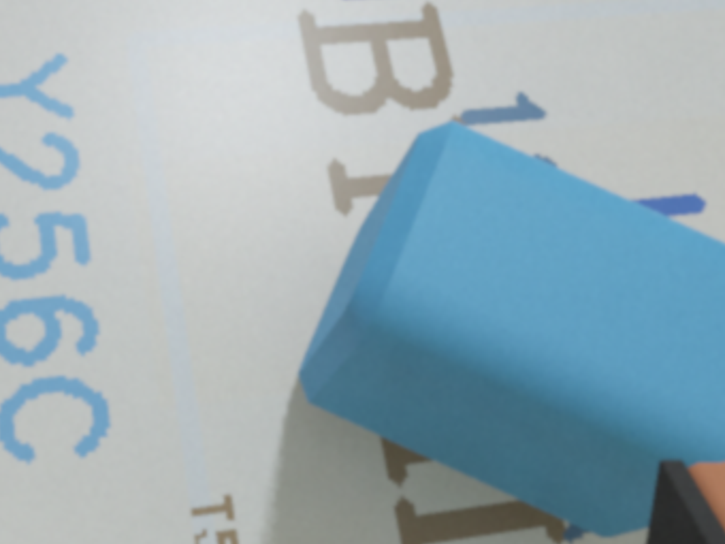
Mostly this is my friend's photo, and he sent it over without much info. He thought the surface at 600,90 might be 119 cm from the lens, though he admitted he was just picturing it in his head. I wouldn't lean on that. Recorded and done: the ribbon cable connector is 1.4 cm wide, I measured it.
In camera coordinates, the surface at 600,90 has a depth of 17 cm.
